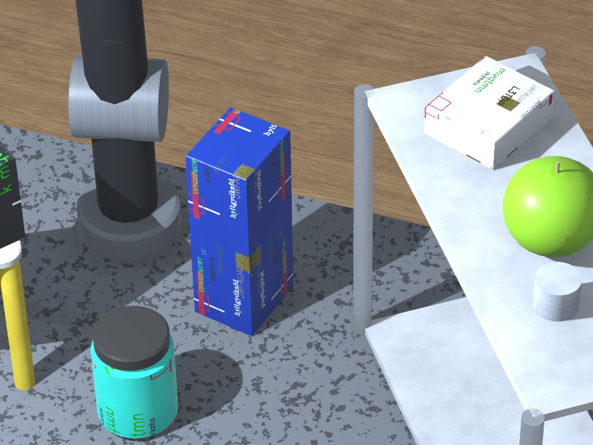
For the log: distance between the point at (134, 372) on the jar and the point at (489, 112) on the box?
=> Approximately 0.38 m.
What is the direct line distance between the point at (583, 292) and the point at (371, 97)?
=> ~0.28 m
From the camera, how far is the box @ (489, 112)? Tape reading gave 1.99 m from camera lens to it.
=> No need to estimate: it's 1.99 m.
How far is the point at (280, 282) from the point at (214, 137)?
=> I get 0.18 m.
